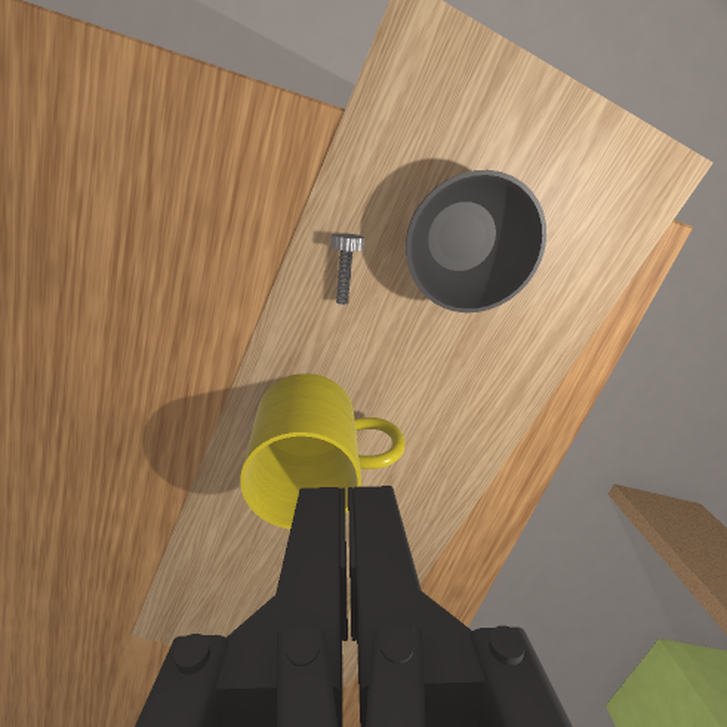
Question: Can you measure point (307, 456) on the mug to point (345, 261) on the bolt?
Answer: 18.2 centimetres

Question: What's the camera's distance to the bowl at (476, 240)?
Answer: 34.3 centimetres

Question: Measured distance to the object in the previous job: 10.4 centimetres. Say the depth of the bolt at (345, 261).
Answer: 32.9 centimetres

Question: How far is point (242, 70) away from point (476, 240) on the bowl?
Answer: 102.1 centimetres

